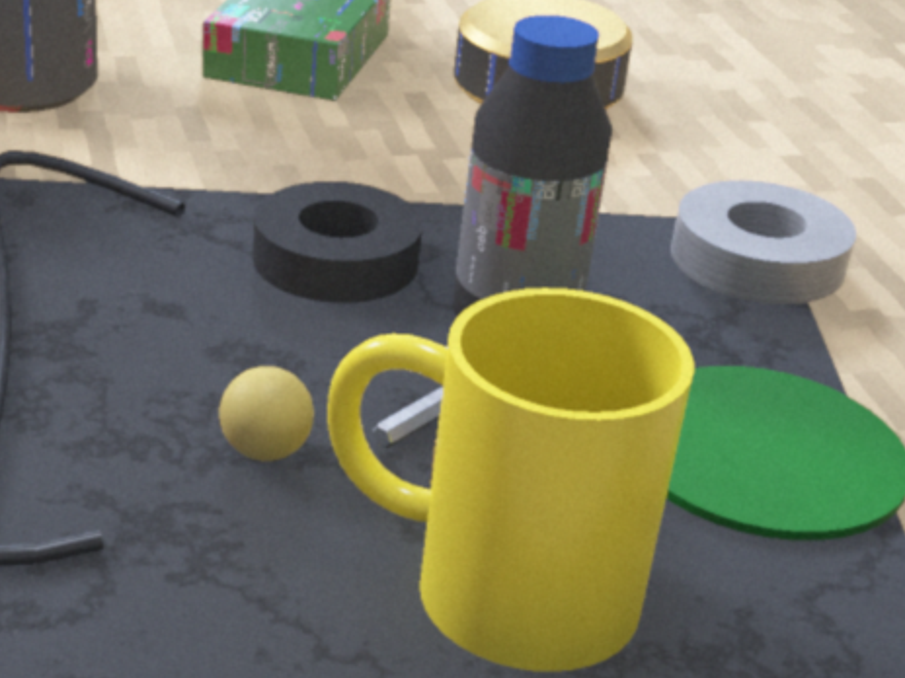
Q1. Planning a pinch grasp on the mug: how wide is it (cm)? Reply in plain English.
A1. Maybe 10.2 cm.

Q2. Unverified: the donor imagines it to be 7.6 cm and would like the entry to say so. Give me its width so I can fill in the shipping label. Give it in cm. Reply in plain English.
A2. Maybe 10.2 cm.

